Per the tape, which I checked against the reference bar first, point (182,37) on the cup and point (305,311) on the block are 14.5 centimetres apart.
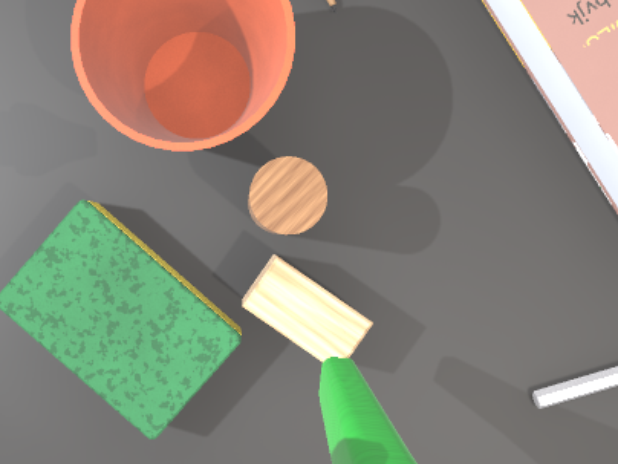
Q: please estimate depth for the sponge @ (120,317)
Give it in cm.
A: The camera is 35.3 centimeters from the sponge @ (120,317).
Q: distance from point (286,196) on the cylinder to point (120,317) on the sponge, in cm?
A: 10 centimeters
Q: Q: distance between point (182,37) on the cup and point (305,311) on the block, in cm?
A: I'll go with the given 14.5 centimeters.
